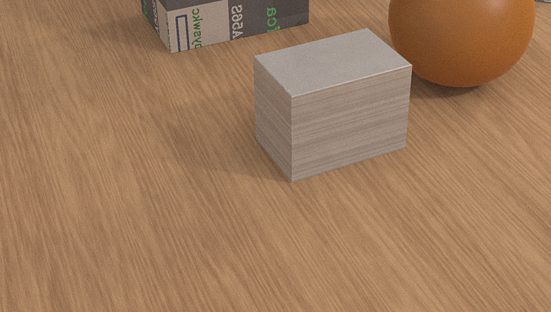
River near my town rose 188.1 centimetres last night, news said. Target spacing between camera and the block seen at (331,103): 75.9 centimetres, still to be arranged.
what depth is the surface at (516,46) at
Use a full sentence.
Seen from the camera, the surface at (516,46) lies at a depth of 48.9 centimetres.
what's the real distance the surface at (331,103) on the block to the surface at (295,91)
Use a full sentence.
The direct distance between the surface at (331,103) on the block and the surface at (295,91) works out to 2 centimetres.
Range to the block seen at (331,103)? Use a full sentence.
The camera is separated from the block seen at (331,103) by 43.6 centimetres.
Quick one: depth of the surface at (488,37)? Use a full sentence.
The scene depth at the surface at (488,37) is 47.8 centimetres.
